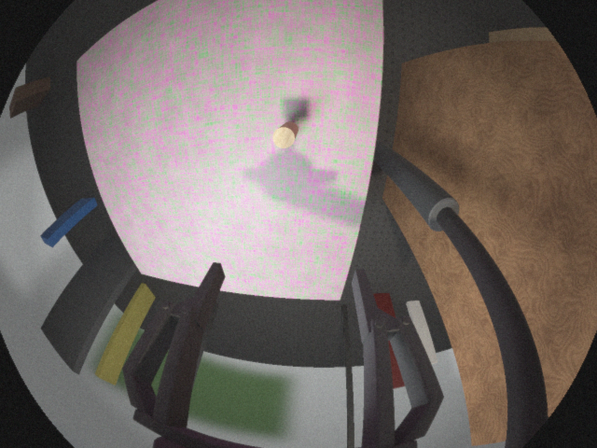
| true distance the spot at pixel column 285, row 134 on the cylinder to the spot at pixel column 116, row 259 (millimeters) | 2126 |
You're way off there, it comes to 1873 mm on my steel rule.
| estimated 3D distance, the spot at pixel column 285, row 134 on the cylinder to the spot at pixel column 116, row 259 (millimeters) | 1873 |
